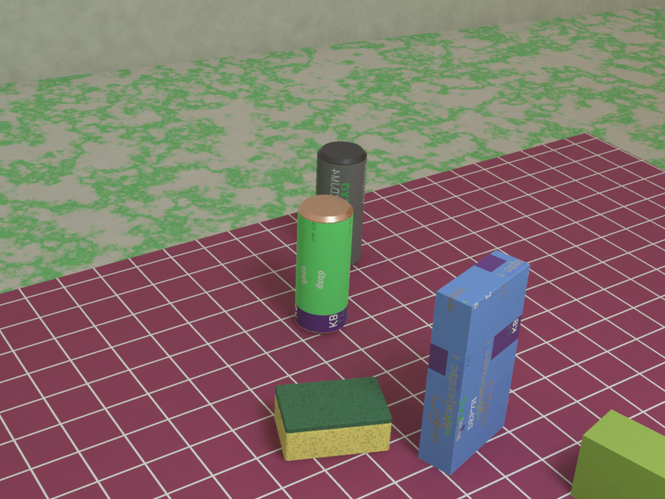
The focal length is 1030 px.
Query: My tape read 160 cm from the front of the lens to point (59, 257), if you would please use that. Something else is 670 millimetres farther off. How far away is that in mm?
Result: 2270 millimetres
